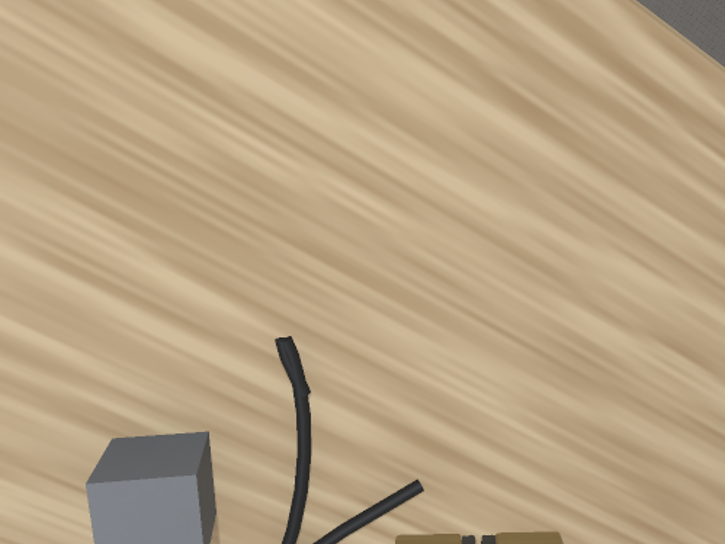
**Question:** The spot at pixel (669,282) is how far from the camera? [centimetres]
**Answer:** 20.6

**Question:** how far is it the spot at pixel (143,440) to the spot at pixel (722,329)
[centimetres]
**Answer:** 17.4

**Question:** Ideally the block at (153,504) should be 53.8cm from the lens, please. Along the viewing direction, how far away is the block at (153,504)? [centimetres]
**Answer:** 17.9

